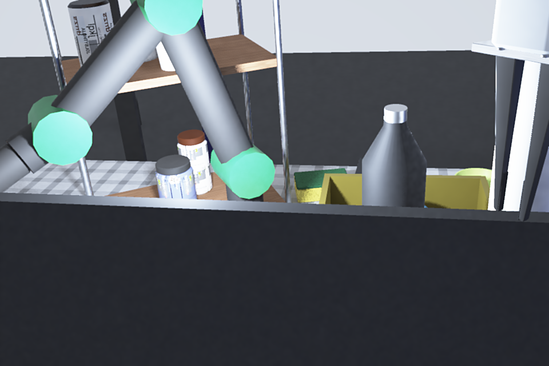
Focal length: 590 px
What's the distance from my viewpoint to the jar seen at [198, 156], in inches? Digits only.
46.6
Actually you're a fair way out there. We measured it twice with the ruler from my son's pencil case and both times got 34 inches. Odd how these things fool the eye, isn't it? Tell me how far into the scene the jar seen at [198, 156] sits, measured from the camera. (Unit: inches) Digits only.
34
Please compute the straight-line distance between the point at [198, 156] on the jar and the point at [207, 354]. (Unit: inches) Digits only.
15.7
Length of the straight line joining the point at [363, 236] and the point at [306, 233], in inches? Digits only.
1.7
